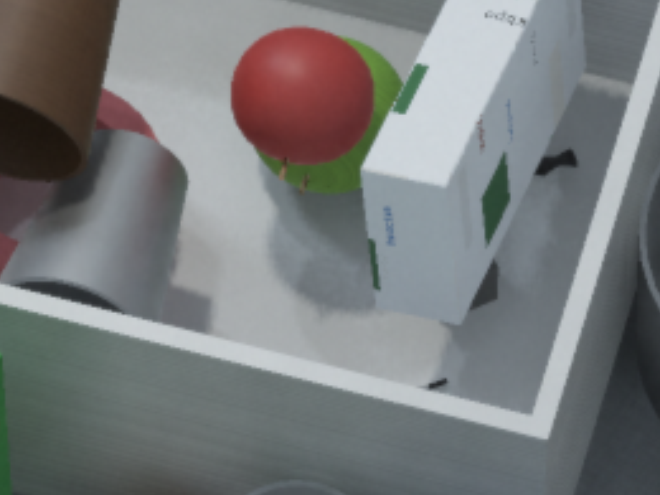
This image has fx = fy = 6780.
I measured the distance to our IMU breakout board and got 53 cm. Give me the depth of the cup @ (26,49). About 302 cm.
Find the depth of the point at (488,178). About 305 cm.
